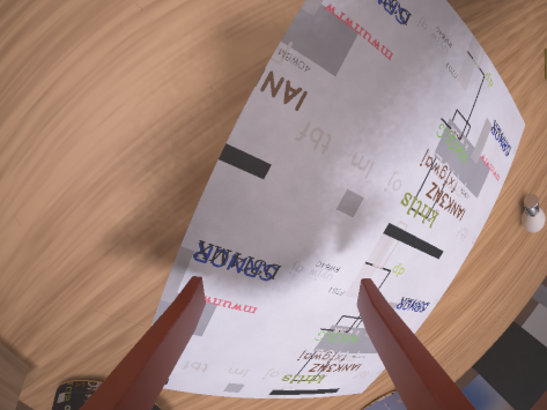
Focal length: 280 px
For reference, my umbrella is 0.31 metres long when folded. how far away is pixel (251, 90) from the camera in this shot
About 0.1 metres

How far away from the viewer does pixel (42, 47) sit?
About 0.07 metres

